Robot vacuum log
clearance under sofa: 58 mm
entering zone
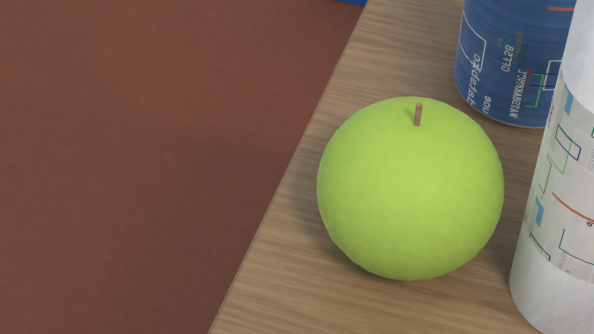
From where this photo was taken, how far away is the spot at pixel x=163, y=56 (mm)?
1774 mm
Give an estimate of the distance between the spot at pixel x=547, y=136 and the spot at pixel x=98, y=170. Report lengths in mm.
1285 mm
